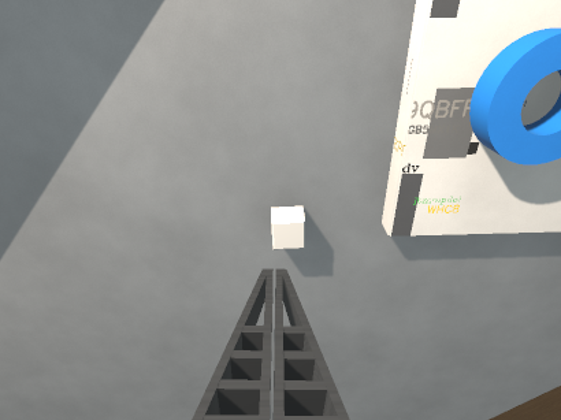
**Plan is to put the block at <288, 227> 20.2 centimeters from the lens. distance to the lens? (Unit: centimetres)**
~22.5cm

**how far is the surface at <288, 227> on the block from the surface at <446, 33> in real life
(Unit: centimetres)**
~13.5cm

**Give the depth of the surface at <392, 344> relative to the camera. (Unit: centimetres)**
~31.2cm

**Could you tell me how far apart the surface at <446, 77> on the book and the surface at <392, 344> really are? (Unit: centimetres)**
~23.2cm

